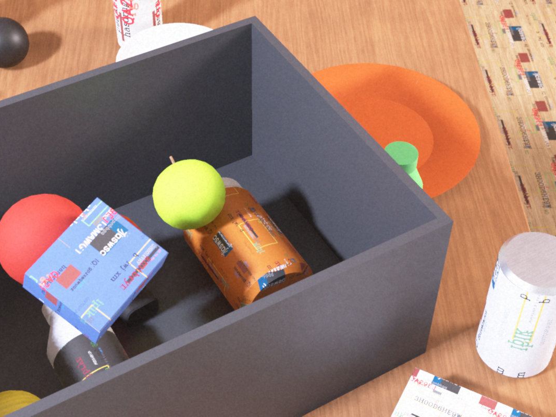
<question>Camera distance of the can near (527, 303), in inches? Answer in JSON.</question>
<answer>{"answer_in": 30.5}</answer>
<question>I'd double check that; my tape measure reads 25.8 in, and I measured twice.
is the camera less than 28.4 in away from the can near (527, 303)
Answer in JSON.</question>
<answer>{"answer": true}</answer>
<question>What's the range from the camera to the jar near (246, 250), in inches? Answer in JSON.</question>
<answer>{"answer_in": 28.2}</answer>
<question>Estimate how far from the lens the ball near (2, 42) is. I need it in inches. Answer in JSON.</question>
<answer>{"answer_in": 36.2}</answer>
